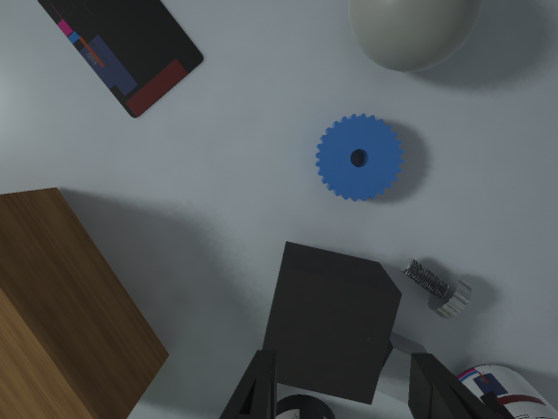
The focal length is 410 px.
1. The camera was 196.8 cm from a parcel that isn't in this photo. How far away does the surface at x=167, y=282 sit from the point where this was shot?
around 24.9 cm
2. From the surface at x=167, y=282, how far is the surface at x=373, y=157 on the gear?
around 14.2 cm
